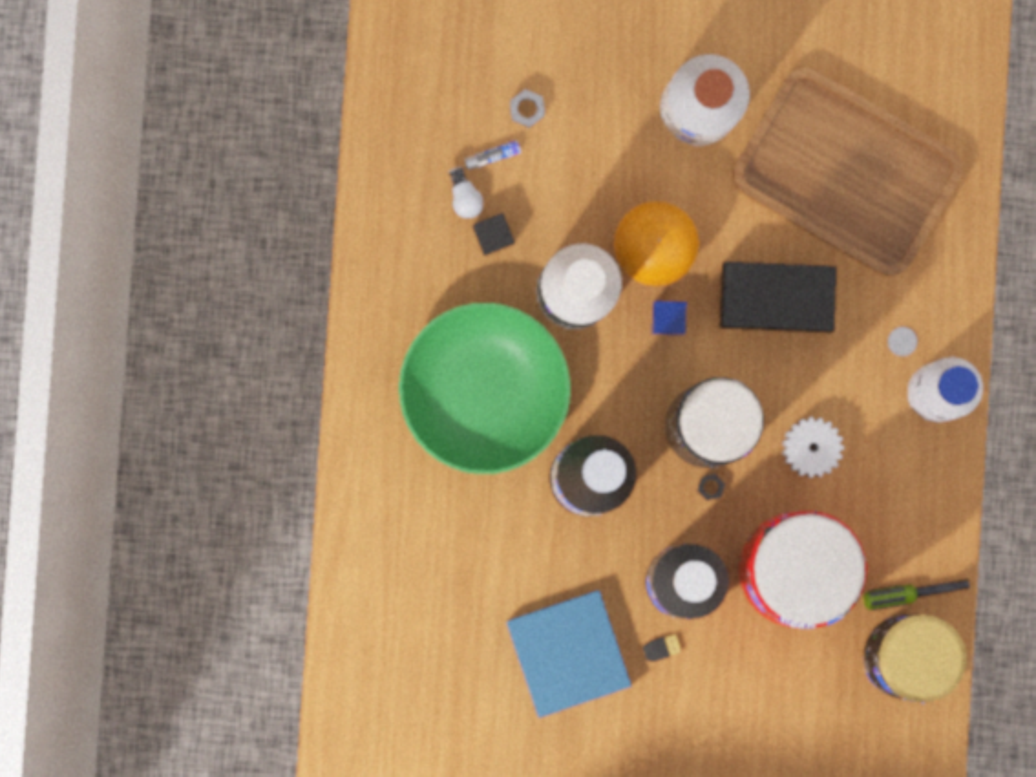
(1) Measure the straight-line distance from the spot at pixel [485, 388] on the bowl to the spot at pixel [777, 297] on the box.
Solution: My estimate is 0.24 m.
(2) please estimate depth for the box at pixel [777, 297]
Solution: Approximately 3.89 m.
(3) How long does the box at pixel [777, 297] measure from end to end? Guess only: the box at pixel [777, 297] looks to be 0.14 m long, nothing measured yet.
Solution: It measures roughly 0.09 m.
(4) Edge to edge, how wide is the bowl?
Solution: Around 0.13 m across.
